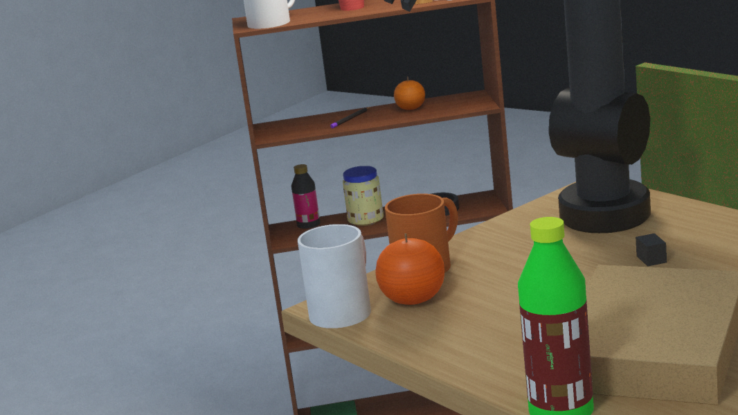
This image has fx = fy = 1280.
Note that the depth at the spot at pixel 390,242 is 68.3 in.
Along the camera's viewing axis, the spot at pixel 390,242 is 68.3 in out.
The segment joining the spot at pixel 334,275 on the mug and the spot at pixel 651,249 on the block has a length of 16.5 in.
